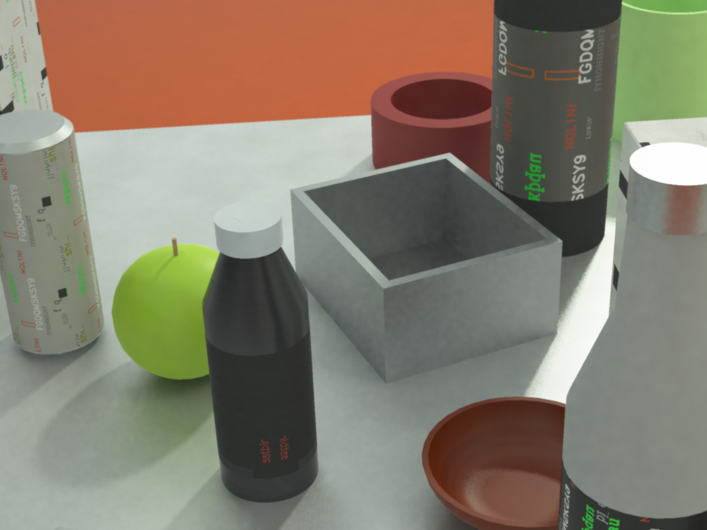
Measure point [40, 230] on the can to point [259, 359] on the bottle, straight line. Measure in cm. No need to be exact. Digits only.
18

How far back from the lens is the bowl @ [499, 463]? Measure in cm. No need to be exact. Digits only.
62

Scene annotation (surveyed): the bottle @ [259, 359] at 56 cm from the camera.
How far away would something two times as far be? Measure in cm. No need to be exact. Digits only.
112

